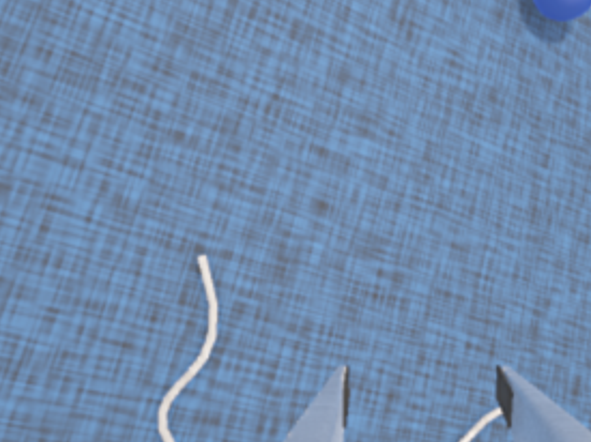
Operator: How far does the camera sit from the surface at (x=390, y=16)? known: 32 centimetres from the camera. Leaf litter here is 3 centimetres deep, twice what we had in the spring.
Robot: 32 centimetres
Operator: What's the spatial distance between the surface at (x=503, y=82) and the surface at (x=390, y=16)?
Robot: 8 centimetres
